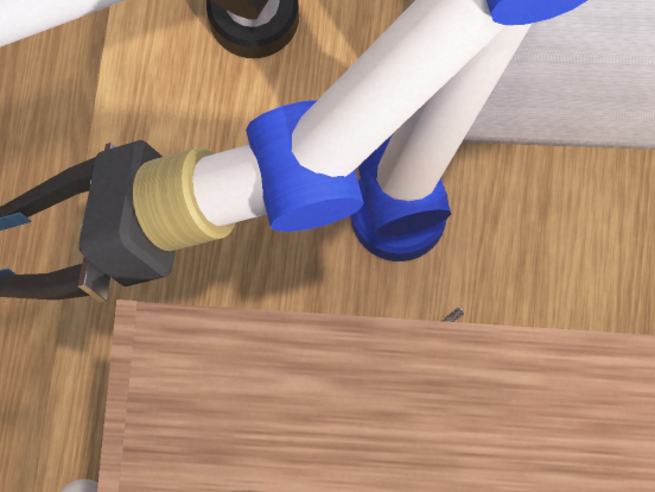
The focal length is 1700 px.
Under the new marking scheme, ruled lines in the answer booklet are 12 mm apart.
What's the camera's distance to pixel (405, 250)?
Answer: It's about 1352 mm away.
